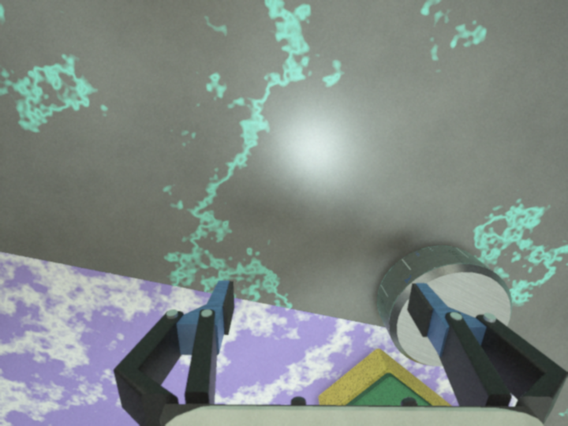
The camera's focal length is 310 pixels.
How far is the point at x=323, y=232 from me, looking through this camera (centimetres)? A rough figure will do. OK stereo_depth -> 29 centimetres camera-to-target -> 29 centimetres
